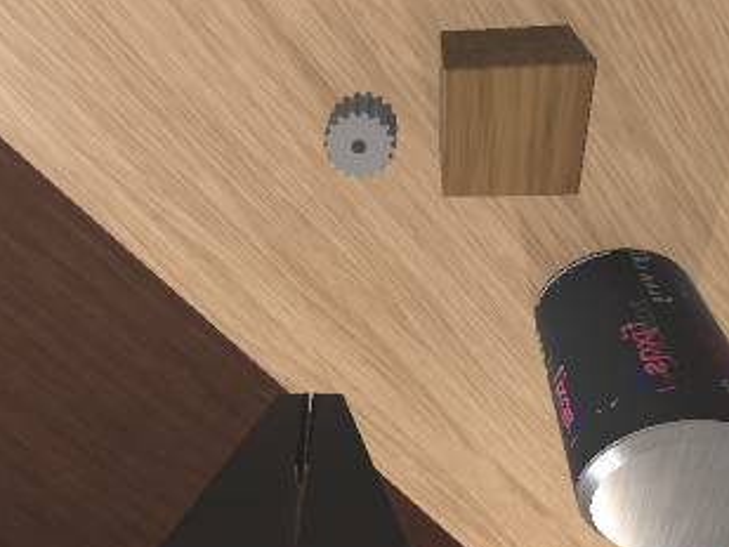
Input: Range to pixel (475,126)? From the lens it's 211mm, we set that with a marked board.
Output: 211mm.
